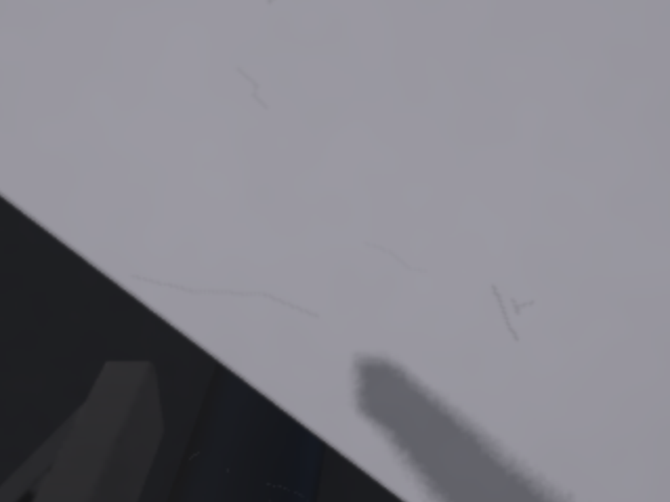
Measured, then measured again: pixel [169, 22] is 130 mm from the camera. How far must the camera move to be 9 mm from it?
121 mm

